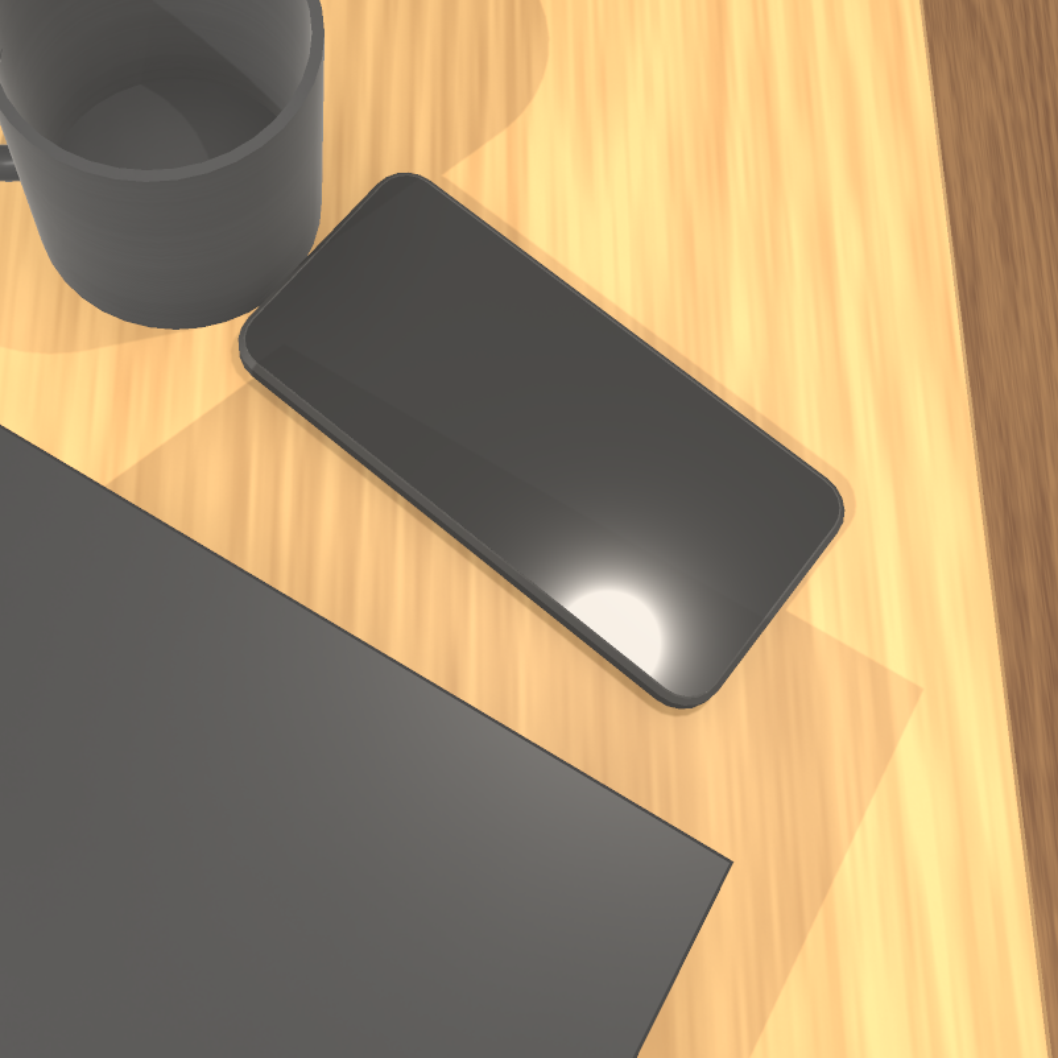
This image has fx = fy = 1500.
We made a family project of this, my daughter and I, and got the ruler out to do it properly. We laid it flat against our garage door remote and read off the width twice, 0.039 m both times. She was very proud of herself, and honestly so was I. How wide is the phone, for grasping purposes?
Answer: 0.077 m
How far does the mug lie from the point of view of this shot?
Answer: 0.436 m
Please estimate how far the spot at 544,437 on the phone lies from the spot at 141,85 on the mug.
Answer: 0.156 m
